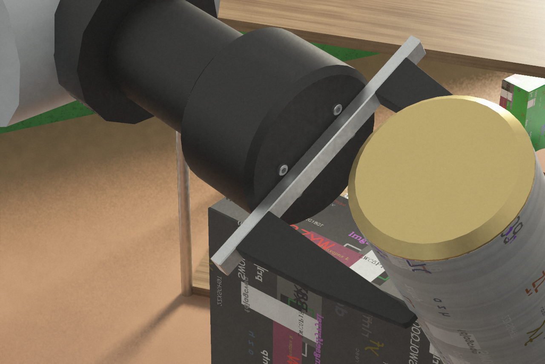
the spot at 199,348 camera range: 39.2 in.
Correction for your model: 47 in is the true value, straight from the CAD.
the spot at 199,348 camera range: 47 in.
